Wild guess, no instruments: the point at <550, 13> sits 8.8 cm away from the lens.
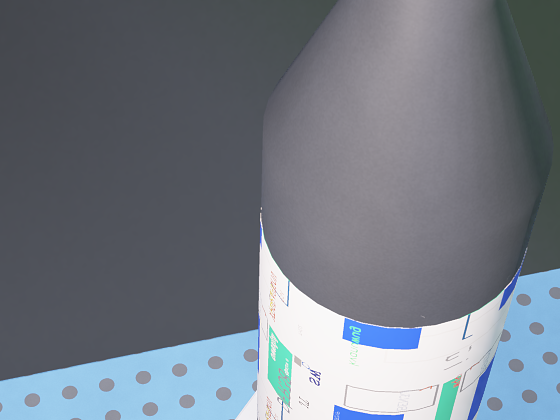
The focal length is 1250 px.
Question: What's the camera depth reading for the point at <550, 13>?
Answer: around 203.6 cm

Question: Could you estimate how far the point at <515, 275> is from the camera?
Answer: around 34.6 cm

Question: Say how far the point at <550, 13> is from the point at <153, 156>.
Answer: around 70.2 cm

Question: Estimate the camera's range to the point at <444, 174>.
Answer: around 29.6 cm

